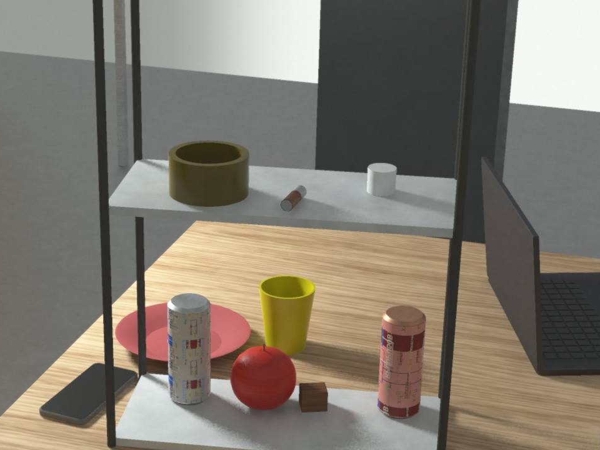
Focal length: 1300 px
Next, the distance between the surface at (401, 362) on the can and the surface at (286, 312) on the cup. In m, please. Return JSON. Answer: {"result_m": 0.23}
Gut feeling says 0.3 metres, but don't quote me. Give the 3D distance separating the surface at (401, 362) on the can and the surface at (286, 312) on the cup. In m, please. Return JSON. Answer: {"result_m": 0.23}
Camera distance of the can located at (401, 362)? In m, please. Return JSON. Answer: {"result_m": 1.59}
